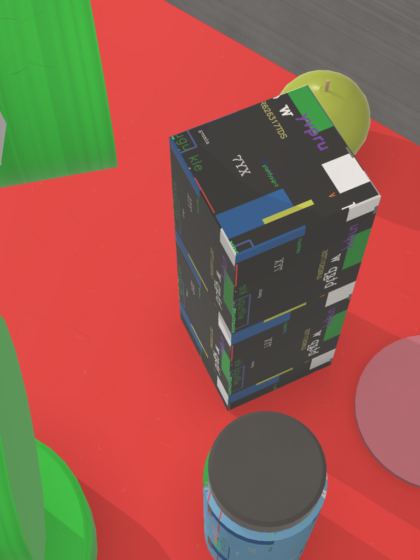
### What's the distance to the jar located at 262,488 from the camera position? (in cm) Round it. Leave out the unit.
43

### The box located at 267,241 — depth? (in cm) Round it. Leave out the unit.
41

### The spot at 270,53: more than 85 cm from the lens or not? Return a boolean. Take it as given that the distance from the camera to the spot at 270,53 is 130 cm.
true

